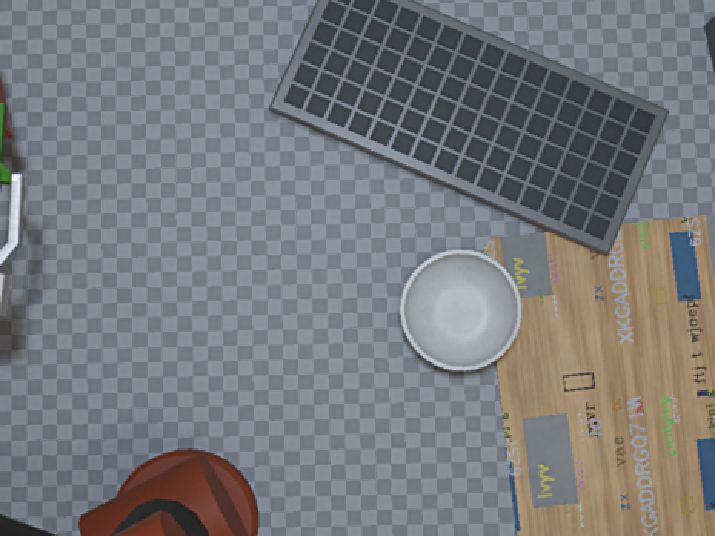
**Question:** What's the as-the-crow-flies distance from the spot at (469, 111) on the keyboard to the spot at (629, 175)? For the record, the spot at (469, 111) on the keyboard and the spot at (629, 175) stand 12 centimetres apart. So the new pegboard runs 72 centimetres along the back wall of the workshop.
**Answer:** 12 centimetres

